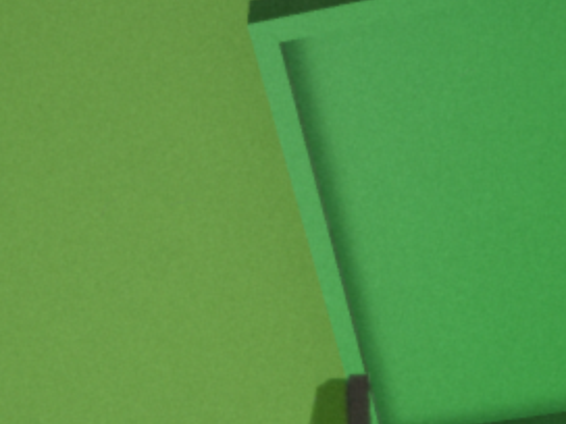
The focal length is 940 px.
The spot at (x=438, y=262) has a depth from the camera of 247 mm.
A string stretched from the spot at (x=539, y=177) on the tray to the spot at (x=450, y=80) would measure 37 mm.
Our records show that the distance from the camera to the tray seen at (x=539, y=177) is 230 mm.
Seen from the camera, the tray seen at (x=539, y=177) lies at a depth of 230 mm.
